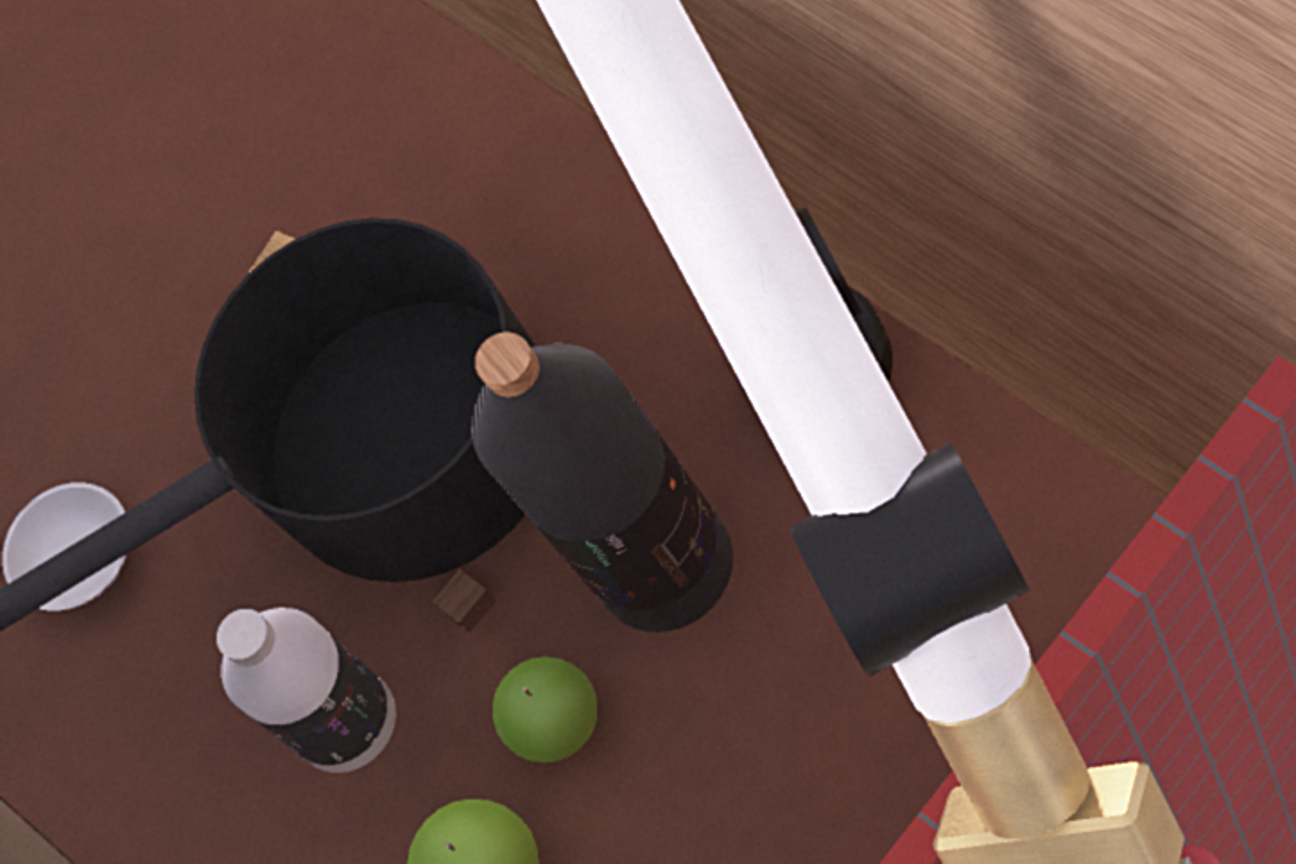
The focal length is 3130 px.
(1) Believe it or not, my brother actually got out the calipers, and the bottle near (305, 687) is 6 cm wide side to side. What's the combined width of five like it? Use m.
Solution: That comes to 0.3 m.
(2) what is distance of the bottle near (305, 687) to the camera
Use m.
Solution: It's 1.71 m away.
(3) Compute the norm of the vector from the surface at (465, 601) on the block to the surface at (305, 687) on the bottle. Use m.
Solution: It comes to 0.13 m.
